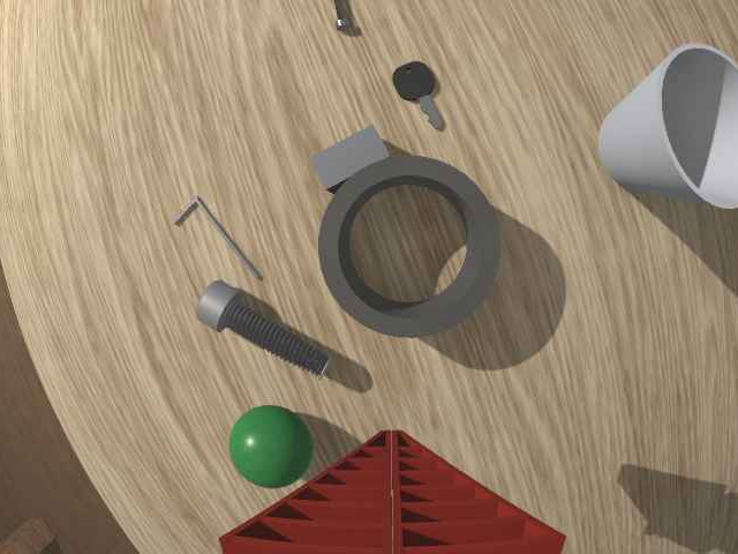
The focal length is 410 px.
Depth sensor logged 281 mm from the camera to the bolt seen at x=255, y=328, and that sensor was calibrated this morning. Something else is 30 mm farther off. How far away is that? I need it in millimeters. 311
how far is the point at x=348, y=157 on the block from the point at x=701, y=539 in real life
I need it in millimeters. 582
